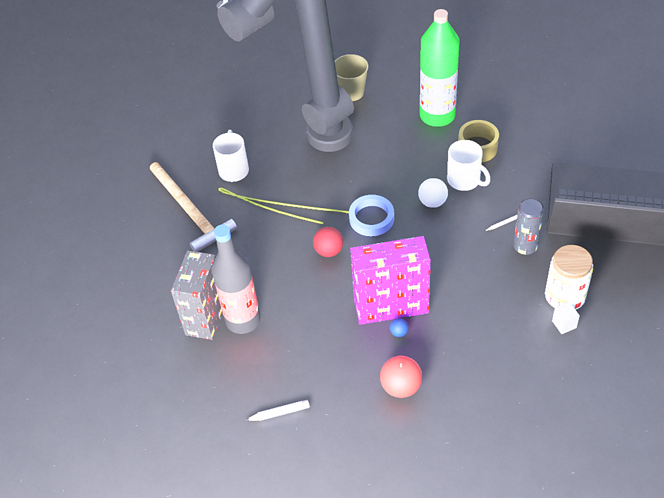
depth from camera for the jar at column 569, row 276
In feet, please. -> Around 6.5 feet.
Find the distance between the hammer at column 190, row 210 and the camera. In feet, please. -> Estimated at 7.5 feet.
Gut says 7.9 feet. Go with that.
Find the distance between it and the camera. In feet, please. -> It's roughly 7.5 feet from the lens.
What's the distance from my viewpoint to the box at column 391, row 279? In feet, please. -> About 6.5 feet.
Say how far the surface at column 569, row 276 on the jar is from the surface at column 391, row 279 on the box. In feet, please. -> Approximately 1.2 feet.
